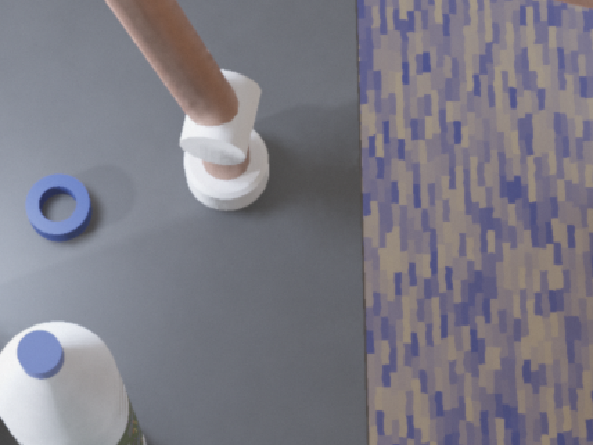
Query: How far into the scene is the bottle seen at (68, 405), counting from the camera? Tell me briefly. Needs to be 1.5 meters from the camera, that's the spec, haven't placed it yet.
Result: 1.28 meters, roughly.
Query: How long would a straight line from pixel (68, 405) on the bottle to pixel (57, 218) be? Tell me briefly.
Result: They're about 0.35 meters apart.
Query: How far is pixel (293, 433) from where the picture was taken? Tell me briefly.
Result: Depth: 1.54 meters.
